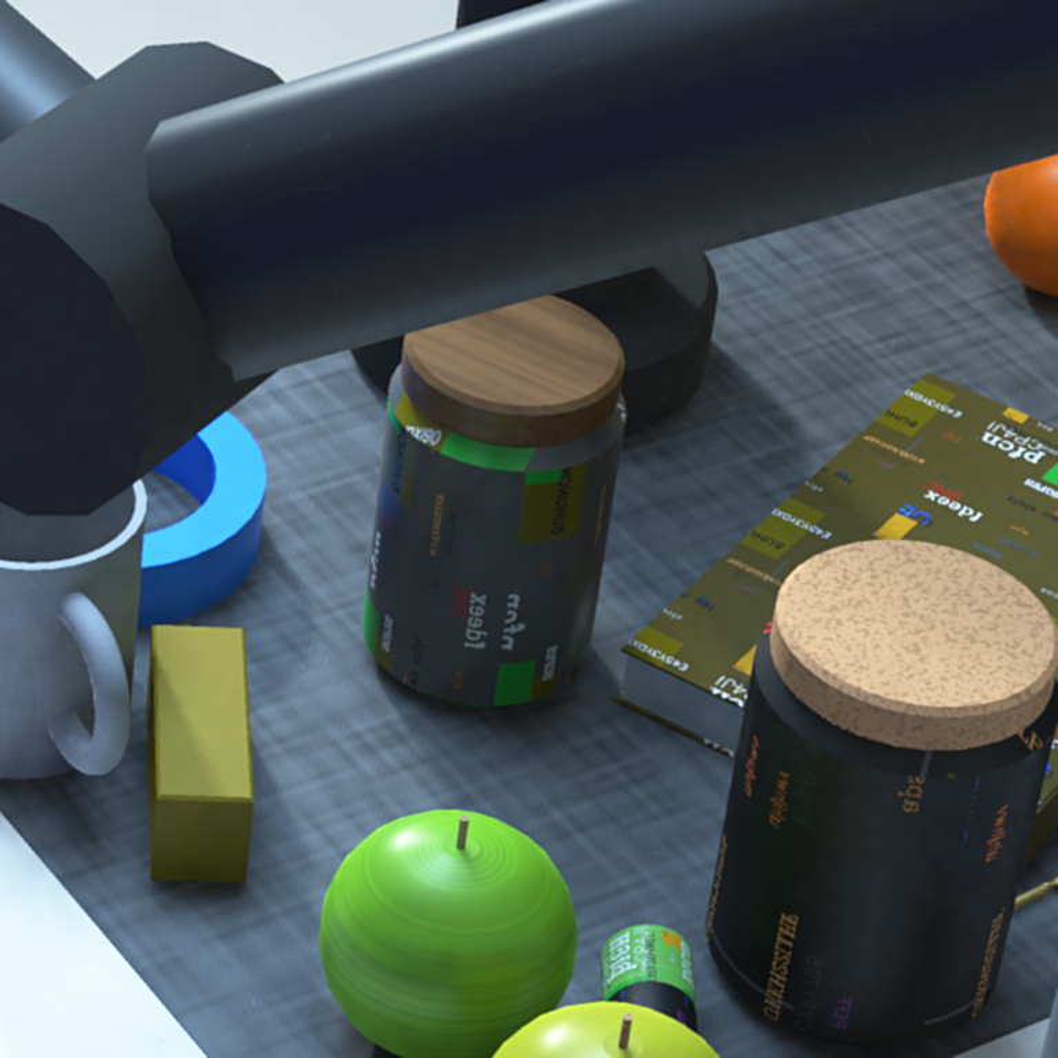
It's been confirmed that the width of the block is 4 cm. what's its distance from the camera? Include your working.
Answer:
Physical size ≈ 4.0 cm (from the question)
Edges: (148, 755), (250, 753)
Apparent size = √((250 - 148)² + (755 - 753)²) = 102 px
Focal length ≈ 4470 px
Depth = focal length · physical size / apparent size = 4470 · 4.0 / 102 = 175.3 cm
